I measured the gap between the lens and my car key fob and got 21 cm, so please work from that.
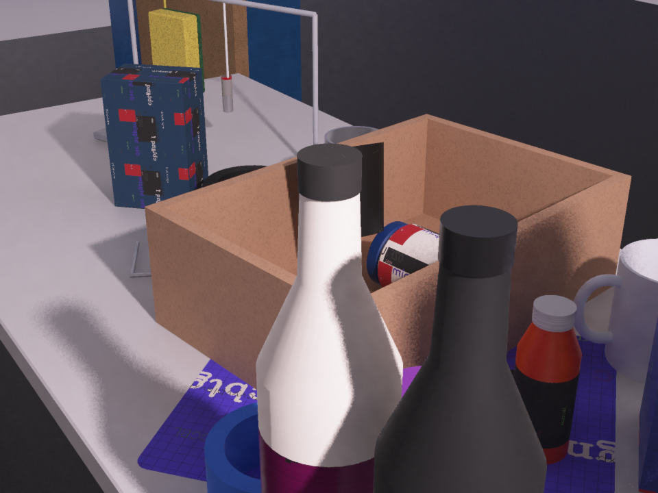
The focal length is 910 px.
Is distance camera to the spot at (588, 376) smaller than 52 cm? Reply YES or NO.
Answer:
NO
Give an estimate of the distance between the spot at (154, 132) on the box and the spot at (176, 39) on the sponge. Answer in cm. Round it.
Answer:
22 cm
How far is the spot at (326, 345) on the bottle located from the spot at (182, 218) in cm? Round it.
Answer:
38 cm
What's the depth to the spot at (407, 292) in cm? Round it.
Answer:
68 cm
